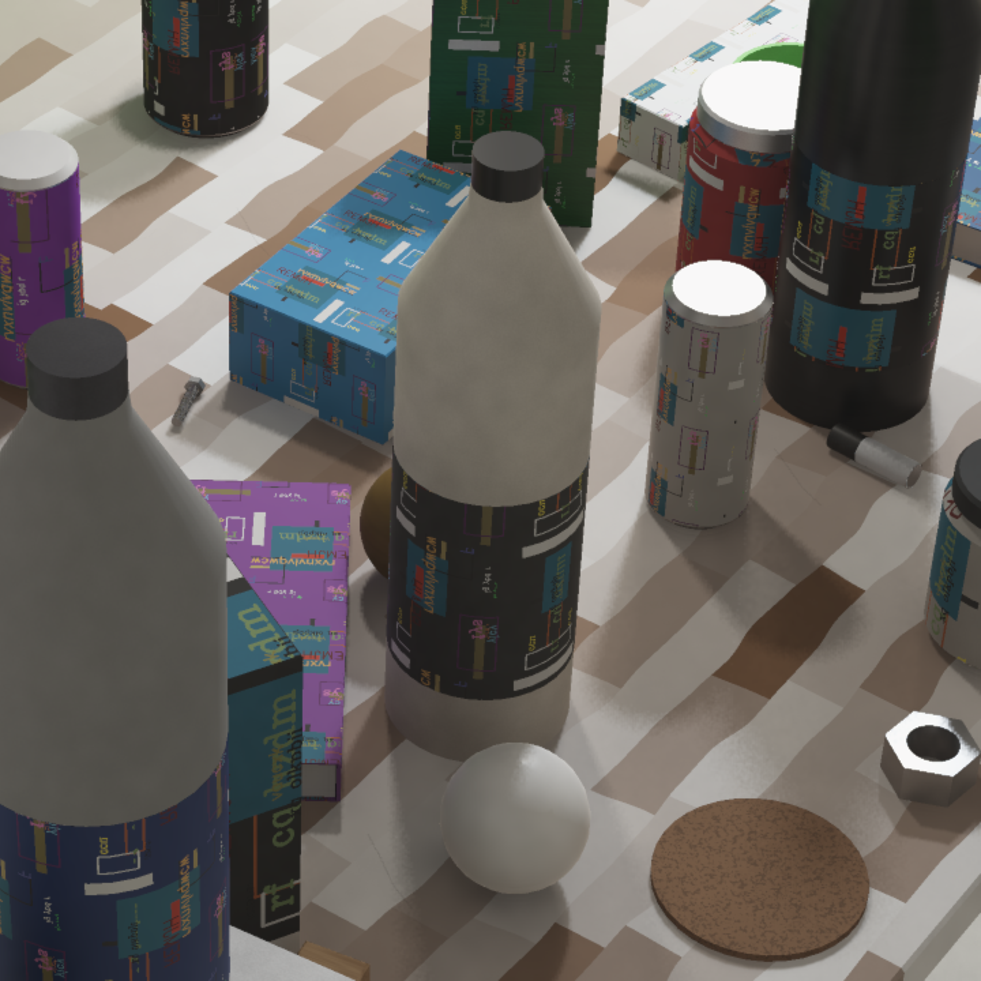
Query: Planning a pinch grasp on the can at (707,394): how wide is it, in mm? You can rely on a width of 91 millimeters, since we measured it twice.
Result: 91
